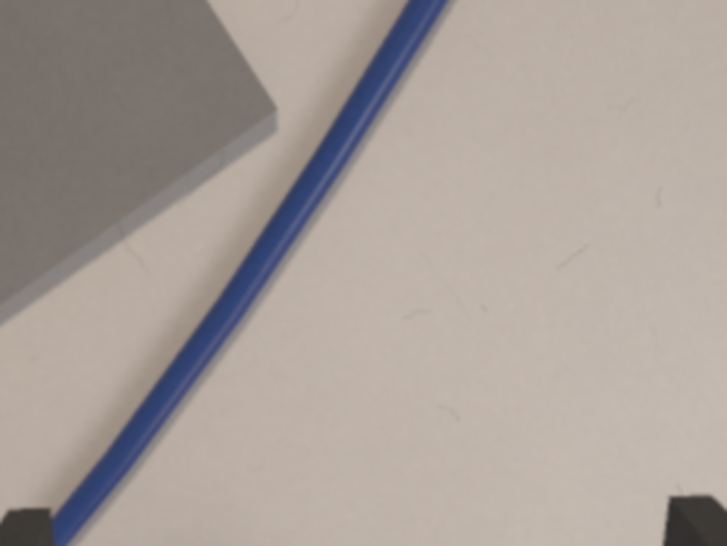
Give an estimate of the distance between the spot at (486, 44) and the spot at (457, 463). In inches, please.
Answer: Roughly 3.4 inches
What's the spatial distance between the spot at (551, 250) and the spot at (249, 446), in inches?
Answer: Roughly 3 inches
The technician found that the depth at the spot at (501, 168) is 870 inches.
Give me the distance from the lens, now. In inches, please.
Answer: I think there's been a mix-up: it looks like 8.5 inches, not 870 inches.
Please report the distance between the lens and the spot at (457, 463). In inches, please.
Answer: Roughly 9 inches
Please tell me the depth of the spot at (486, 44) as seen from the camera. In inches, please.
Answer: Roughly 8.3 inches
